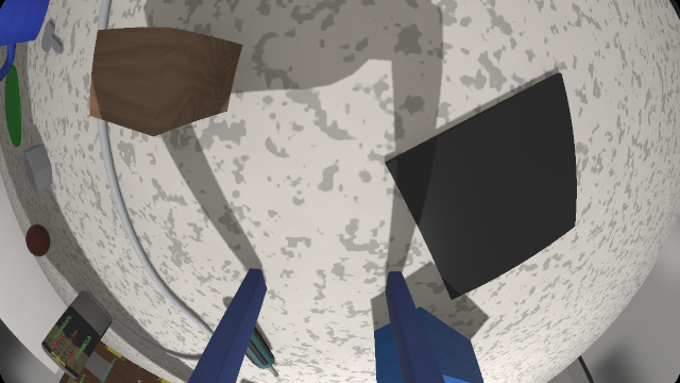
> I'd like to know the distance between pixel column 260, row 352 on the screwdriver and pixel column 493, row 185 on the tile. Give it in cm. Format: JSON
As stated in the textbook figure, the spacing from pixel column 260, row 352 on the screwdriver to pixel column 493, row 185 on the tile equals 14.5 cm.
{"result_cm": 14.5}
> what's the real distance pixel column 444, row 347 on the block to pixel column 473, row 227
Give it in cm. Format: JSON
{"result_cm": 6.3}
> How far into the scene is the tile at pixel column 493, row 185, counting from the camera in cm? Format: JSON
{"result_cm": 7.4}
